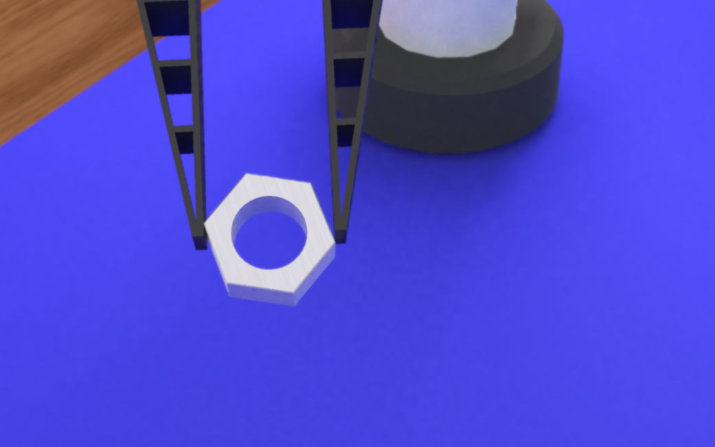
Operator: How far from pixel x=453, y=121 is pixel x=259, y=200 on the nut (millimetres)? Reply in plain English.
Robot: Around 301 millimetres.
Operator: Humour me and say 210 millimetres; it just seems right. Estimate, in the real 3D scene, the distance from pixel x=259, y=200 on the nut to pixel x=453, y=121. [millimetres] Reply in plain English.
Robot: 301 millimetres
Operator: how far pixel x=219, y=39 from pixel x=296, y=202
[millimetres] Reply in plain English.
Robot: 383 millimetres or so.
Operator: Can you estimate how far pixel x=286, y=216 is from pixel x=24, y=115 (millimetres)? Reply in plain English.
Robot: They're about 559 millimetres apart.
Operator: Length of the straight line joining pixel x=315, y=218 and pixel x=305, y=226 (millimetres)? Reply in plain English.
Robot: Around 5 millimetres, point to point.
